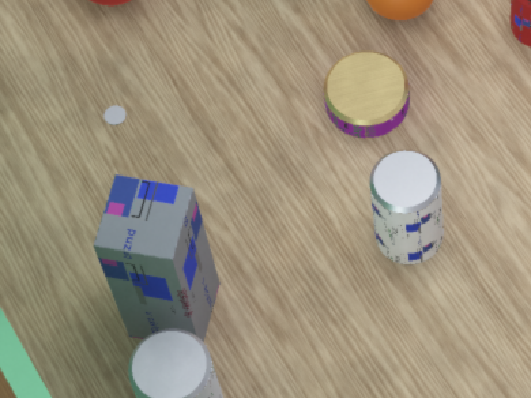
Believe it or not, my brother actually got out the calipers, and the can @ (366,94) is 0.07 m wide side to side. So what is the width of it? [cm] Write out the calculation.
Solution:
Actual size = 7.0 cm (as stated)
So the width is 7.0 cm.
